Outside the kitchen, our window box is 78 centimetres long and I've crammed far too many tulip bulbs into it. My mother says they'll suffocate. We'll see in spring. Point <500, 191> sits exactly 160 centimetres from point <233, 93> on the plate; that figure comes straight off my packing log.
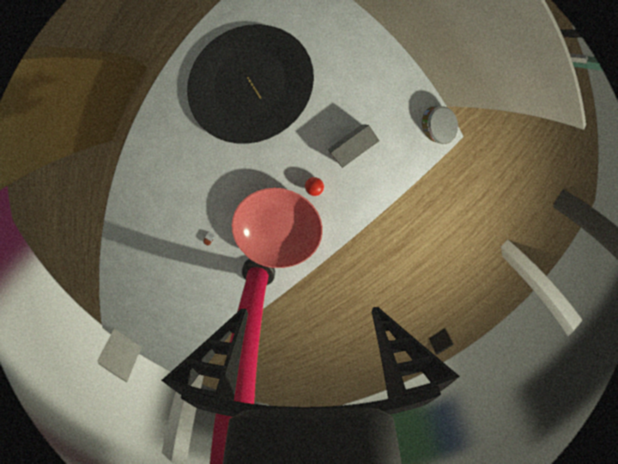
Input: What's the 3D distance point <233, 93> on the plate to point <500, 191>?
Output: 160 centimetres
